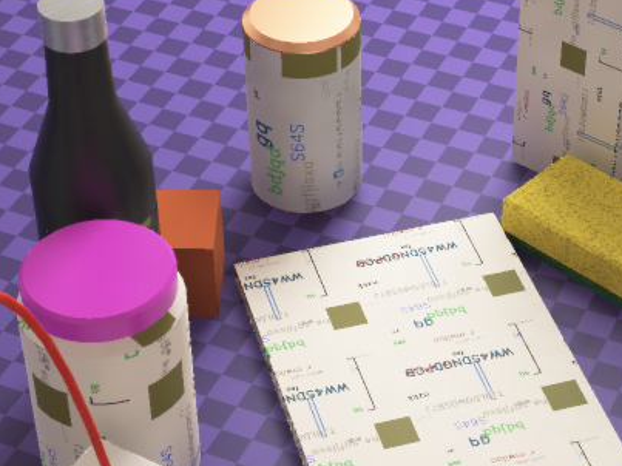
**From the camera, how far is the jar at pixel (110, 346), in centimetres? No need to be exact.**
83 centimetres

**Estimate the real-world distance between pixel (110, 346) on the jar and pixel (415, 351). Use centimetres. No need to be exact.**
21 centimetres

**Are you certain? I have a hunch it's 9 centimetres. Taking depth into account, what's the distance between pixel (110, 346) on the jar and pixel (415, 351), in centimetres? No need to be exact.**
21 centimetres

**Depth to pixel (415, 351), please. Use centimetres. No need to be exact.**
97 centimetres

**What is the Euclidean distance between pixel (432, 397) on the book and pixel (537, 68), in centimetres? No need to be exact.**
22 centimetres

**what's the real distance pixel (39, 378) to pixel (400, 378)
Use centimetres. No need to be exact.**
20 centimetres

